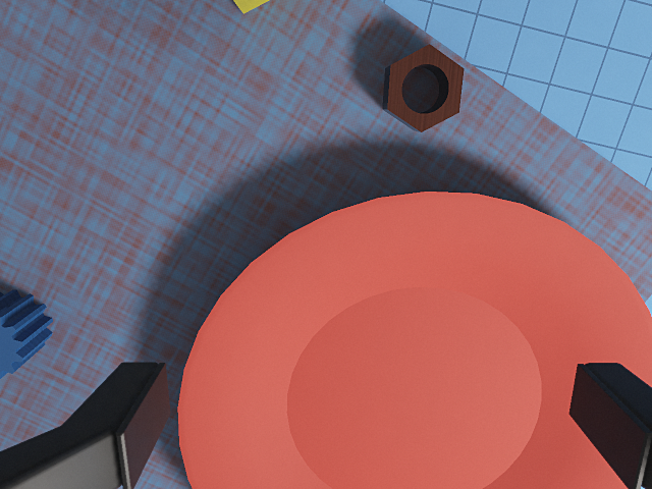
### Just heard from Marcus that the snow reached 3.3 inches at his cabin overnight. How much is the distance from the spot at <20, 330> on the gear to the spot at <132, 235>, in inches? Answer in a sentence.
The spot at <20, 330> on the gear and the spot at <132, 235> are 2.2 inches apart.

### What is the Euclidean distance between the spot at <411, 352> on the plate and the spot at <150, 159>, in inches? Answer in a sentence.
From the spot at <411, 352> on the plate to the spot at <150, 159> it is 5.2 inches.

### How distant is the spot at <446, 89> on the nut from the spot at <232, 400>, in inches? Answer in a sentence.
The vector from the spot at <446, 89> on the nut to the spot at <232, 400> has a length of 5.9 inches.

